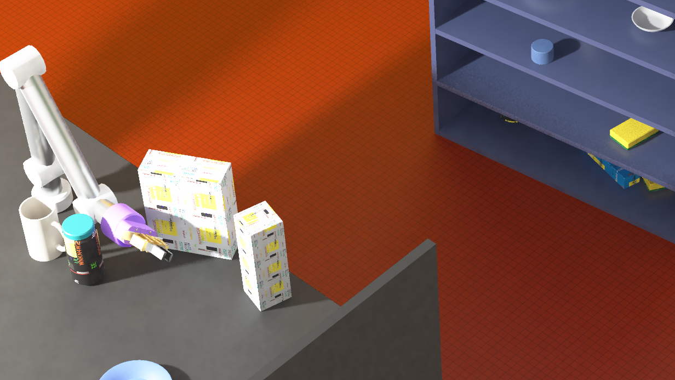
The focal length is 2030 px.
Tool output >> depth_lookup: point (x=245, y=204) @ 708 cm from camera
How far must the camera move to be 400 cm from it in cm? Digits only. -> 308
